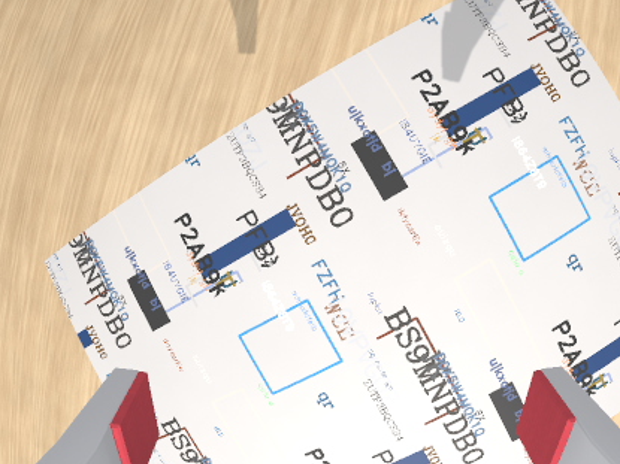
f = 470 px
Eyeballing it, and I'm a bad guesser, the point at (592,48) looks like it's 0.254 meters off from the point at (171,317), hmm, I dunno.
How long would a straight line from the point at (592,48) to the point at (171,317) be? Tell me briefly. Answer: About 0.24 meters.
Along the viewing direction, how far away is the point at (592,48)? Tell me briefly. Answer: Roughly 0.178 meters from the viewpoint.
